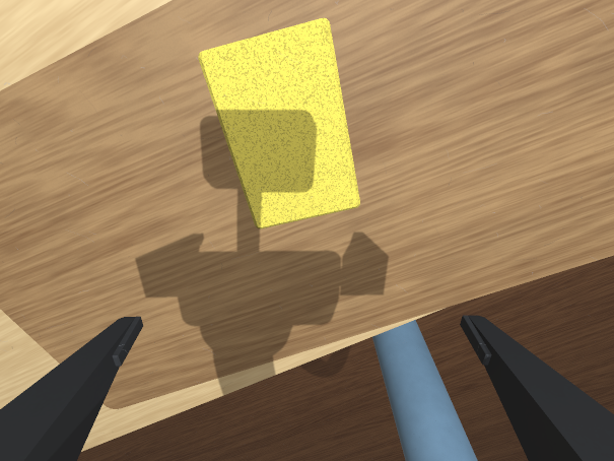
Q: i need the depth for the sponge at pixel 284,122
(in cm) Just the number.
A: 19.2
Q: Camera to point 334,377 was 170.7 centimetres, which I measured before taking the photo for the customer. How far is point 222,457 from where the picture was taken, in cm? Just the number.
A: 200.6
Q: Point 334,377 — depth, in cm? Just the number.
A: 170.7
